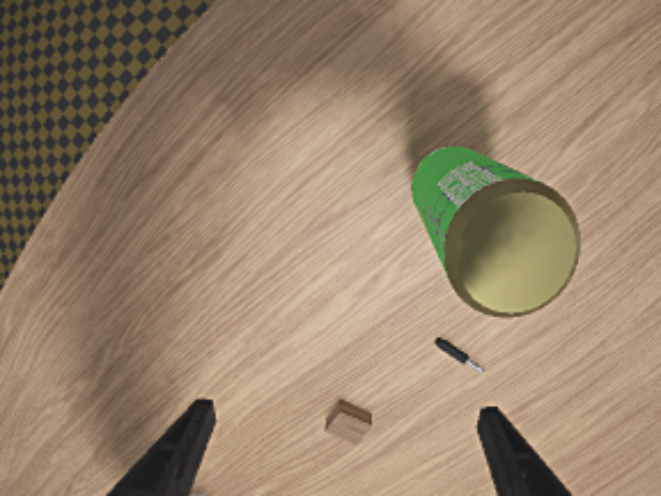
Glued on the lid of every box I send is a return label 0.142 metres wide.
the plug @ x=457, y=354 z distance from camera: 0.303 metres
